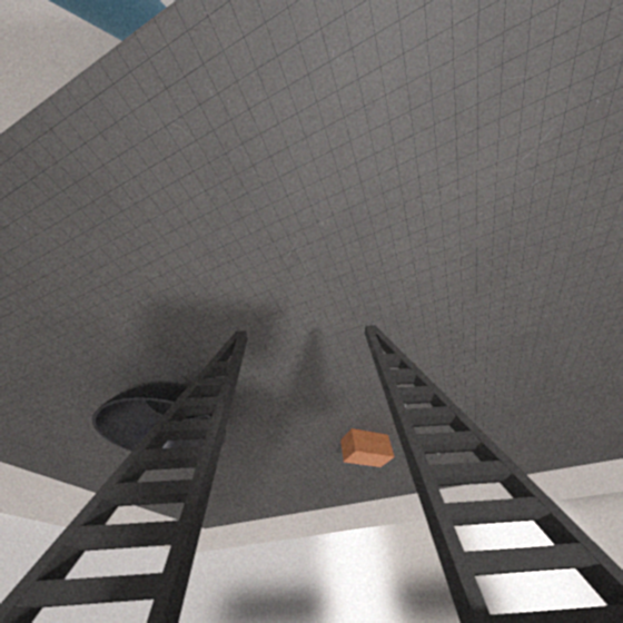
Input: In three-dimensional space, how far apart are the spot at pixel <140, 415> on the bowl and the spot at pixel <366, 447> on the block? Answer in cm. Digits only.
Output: 27.9
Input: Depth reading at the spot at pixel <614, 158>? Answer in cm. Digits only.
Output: 14
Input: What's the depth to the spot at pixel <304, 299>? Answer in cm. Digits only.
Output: 19.3
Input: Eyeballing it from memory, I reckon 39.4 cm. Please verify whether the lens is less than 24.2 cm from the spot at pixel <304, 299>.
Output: yep
